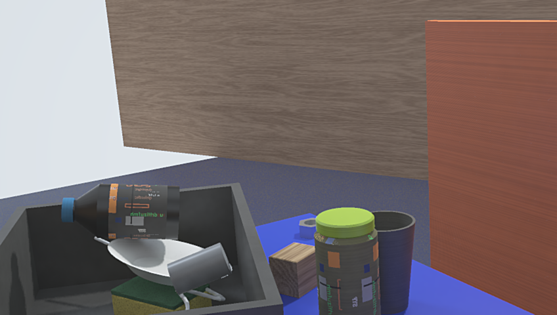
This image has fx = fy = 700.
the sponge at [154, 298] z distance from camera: 805 millimeters
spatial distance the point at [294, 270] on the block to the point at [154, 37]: 5200 millimeters
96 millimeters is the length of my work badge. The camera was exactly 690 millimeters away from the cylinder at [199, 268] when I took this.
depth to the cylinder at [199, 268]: 690 millimeters
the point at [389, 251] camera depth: 737 millimeters
